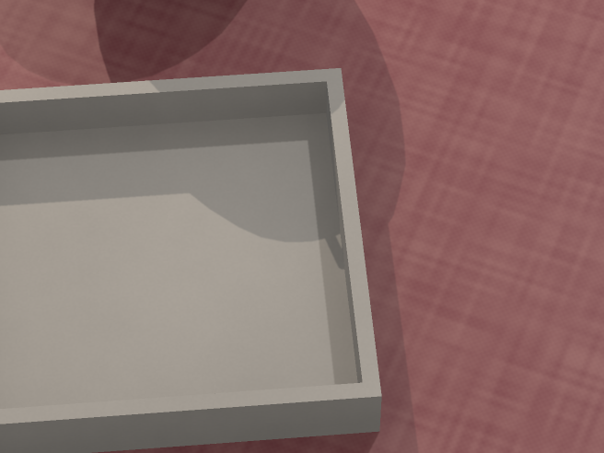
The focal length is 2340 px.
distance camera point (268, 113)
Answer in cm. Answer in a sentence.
The depth is 62.1 cm.
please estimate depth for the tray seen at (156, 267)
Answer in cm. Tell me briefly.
Roughly 59.4 cm from the viewpoint.
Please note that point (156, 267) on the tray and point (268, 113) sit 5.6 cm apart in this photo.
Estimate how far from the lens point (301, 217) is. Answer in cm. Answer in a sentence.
The depth is 60.4 cm.
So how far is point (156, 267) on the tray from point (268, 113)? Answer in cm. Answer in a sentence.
It comes to 5.6 cm.
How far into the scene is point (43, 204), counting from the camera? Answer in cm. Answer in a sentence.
The depth is 60.6 cm.
